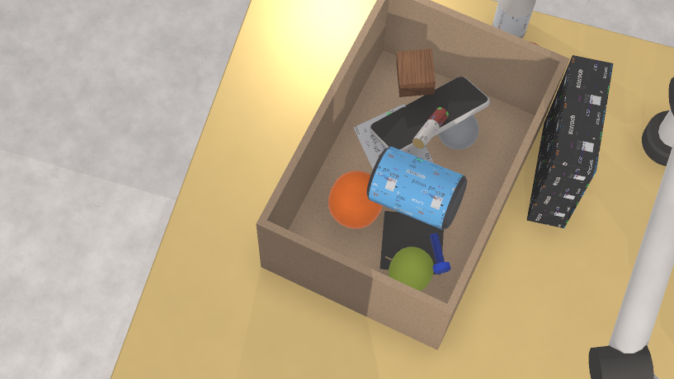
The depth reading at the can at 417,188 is 1.54 metres.
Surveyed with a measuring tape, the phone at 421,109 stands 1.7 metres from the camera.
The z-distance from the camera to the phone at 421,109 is 1.7 metres.
